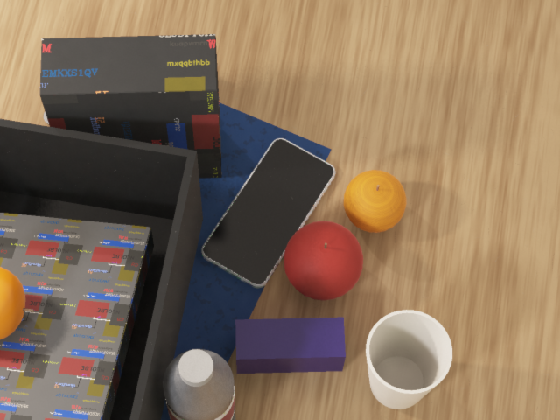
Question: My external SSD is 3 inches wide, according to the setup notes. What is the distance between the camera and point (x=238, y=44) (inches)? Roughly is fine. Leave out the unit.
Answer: 59

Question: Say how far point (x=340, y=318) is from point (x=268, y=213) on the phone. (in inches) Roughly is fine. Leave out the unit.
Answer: 6

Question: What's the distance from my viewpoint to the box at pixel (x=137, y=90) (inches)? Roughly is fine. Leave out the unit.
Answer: 49

